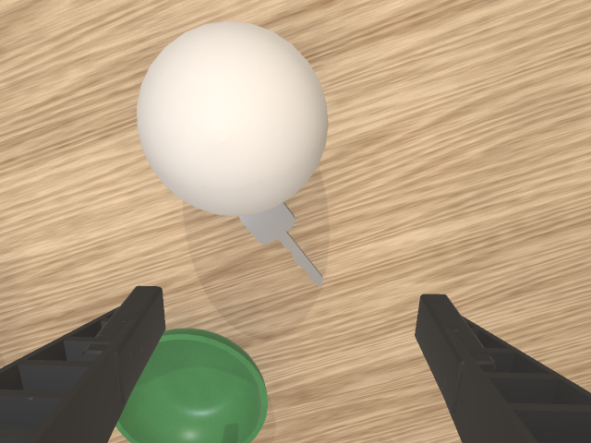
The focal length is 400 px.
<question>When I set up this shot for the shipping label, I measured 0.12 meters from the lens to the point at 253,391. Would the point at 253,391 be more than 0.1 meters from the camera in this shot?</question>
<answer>yes</answer>
